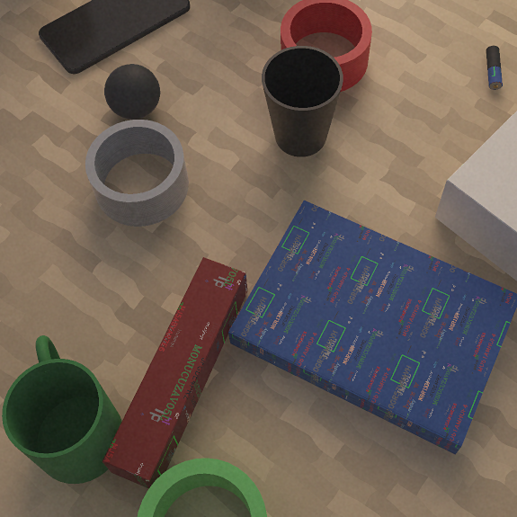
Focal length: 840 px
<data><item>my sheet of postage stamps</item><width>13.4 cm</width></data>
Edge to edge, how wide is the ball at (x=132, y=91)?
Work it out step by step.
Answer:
Depth ~ 84.2 cm
Opposite edges: (104, 91), (159, 91)
Apparent size = 159 - 104 = 55 px
True size = depth * apparent size / focal length = 84.2 * 55 / 840 = 5.5 cm
